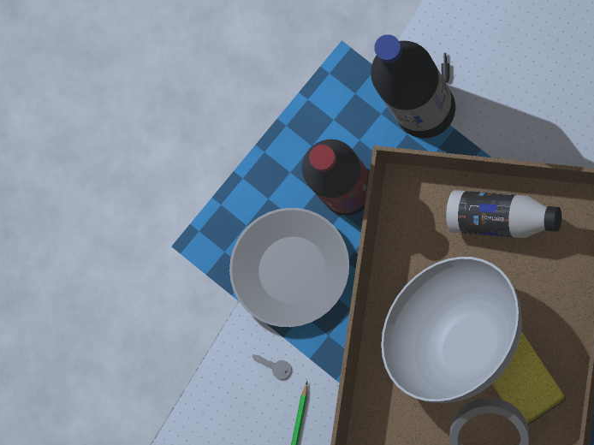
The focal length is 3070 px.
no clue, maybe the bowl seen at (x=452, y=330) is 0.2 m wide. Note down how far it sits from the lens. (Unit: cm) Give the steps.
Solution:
Physical span ≈ 18.5 cm
Edge pixels: (397, 386), (506, 277)
Apparent span = √((506 - 397)² + (386 - 277)²) = 154 px
Depth = focal length · physical span / apparent span = 3070 · 18.5 / 154 = 368.8 cm
